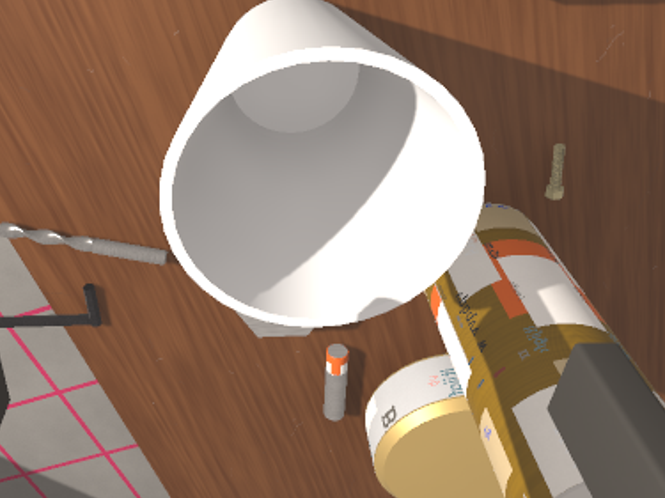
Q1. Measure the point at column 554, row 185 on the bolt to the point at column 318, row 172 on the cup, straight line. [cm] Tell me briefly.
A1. Straight line: 10.6 centimetres.

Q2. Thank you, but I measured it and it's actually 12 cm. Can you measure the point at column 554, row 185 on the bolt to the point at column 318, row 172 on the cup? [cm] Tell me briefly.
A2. 12 centimetres

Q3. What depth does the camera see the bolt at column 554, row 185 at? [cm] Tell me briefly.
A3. 30.6 centimetres.

